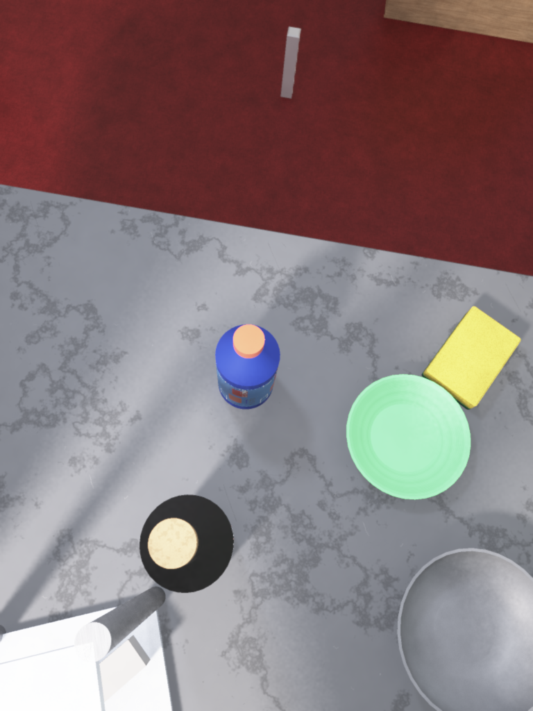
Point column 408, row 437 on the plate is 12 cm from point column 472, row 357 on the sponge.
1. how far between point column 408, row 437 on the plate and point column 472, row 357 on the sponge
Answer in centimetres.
12 centimeters
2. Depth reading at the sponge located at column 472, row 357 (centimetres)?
About 68.4 centimeters
